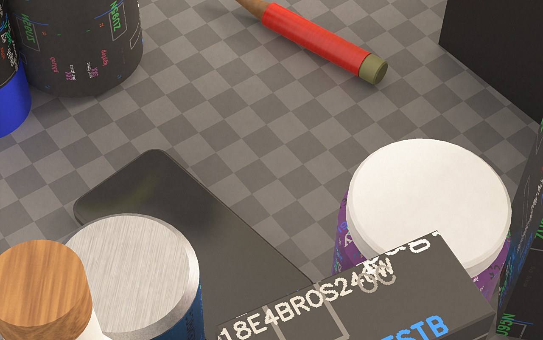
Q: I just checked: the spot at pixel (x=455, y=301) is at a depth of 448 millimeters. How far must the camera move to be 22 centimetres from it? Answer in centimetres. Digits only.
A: 22.8
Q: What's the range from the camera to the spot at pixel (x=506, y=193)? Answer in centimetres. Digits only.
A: 55.9
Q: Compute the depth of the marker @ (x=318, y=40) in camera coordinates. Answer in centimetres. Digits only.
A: 83
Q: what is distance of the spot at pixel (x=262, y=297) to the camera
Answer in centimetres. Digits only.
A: 69.4
